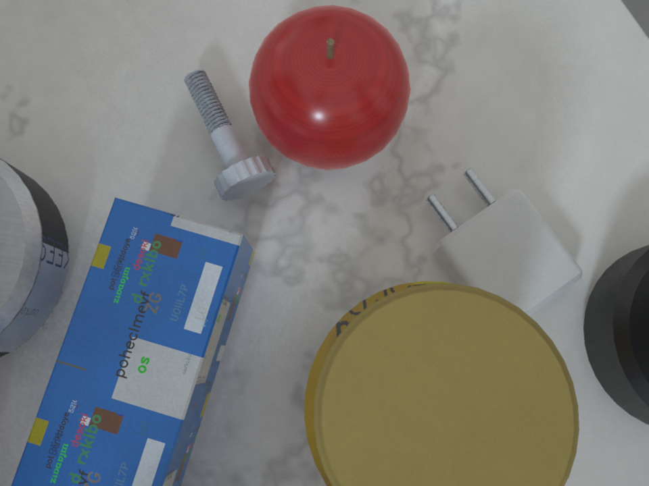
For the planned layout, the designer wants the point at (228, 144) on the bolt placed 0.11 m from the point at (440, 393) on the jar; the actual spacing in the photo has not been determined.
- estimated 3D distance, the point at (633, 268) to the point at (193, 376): 0.16 m
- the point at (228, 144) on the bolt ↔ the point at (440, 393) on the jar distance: 0.148 m
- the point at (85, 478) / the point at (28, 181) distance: 0.113 m
